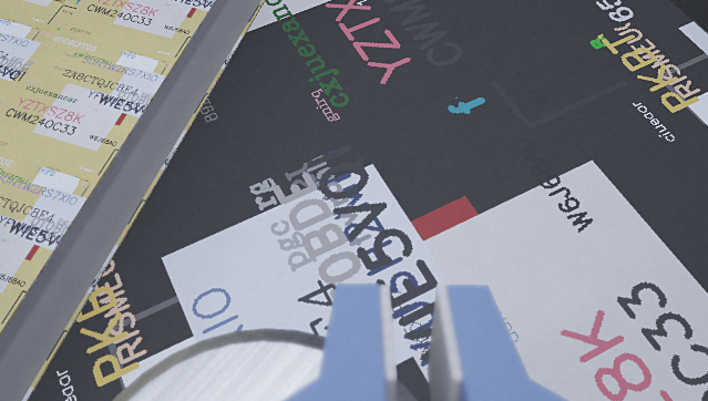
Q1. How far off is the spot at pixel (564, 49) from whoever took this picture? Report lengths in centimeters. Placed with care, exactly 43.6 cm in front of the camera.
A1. 43.6 cm.

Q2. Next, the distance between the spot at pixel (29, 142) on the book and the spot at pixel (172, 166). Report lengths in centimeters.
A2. 7.8 cm.

